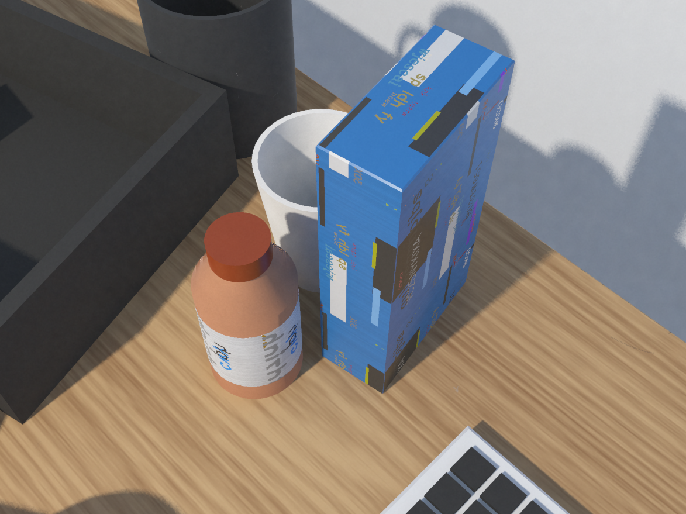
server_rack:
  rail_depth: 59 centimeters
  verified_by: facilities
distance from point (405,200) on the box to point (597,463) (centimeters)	19.9
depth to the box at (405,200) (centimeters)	32.6
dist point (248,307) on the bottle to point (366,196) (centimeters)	9
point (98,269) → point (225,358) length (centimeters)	8.6
